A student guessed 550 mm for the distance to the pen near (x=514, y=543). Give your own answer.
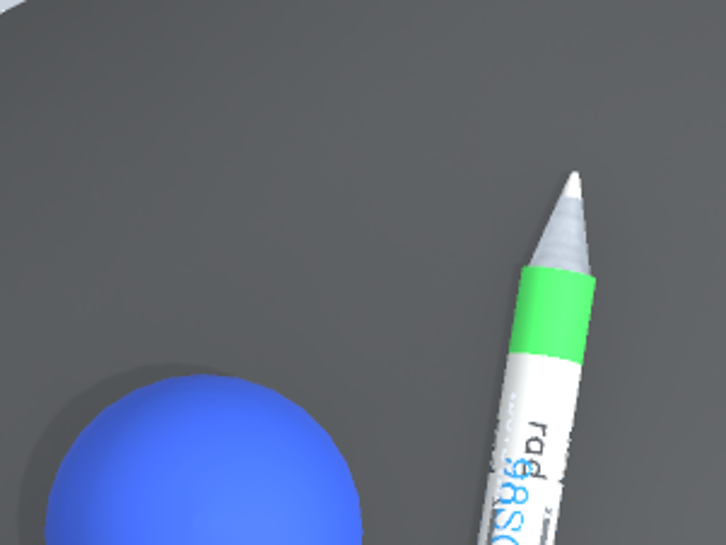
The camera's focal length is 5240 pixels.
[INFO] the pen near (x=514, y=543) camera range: 632 mm
